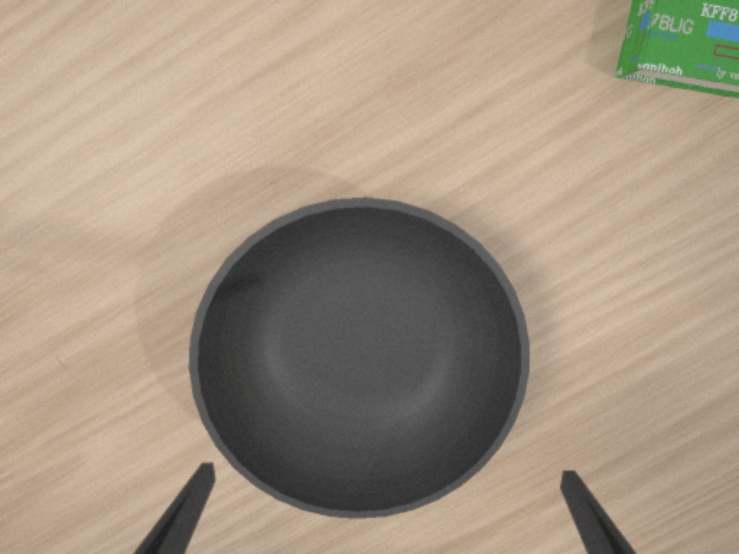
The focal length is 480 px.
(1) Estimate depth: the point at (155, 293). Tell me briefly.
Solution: About 191 millimeters.
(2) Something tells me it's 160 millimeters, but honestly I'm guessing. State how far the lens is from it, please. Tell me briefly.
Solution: Approximately 191 millimeters.
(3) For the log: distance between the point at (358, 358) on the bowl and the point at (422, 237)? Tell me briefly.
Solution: roughly 58 millimeters
